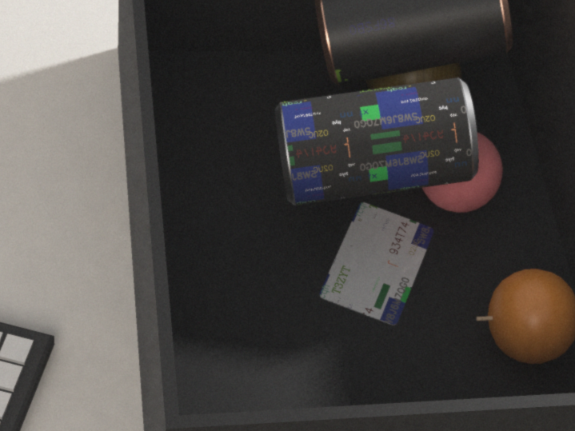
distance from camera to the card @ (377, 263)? Roughly 89.3 cm
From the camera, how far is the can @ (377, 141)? Roughly 82.6 cm
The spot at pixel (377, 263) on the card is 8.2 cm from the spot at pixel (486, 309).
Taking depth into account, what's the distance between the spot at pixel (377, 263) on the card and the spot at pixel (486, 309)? 8.2 cm
